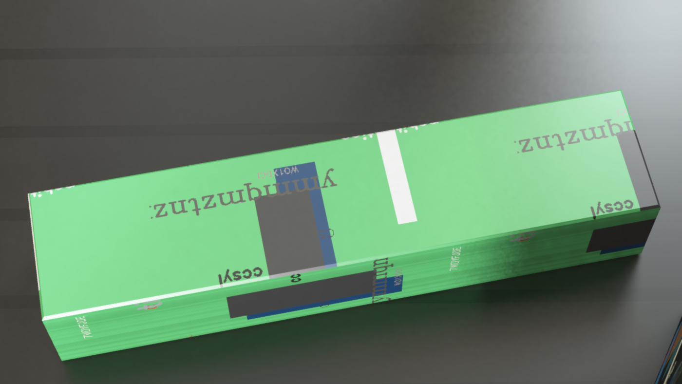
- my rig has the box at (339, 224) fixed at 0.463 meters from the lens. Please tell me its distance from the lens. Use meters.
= 0.463
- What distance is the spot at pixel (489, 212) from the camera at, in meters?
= 0.465
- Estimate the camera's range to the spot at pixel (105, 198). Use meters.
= 0.468
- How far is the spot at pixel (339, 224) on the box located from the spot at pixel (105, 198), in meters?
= 0.075
